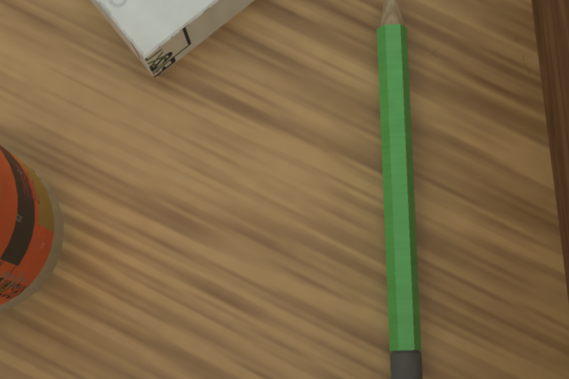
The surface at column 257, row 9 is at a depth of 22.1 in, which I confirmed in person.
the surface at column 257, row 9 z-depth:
22.1 in
